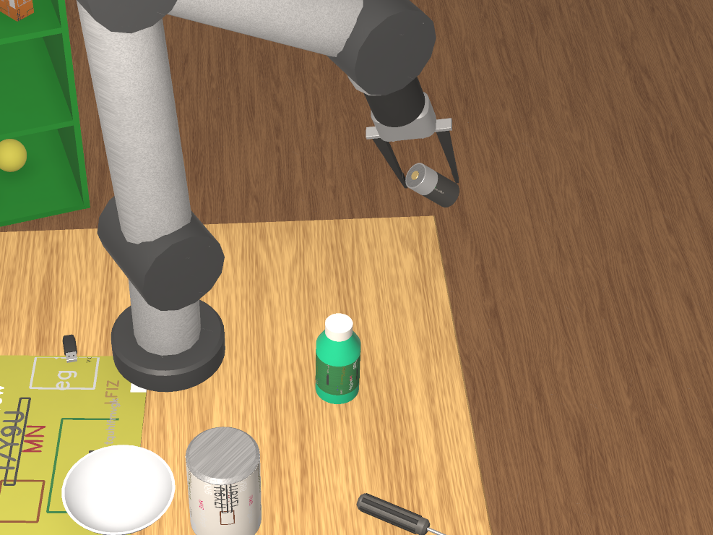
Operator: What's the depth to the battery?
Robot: The battery sits about 1.83 m away.
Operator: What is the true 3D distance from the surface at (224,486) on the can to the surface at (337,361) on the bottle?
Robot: 0.23 m or so.
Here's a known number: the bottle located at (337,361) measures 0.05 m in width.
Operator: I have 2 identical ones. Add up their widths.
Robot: That comes to 0.1 m.
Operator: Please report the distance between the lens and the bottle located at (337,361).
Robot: It's 1.74 m away.
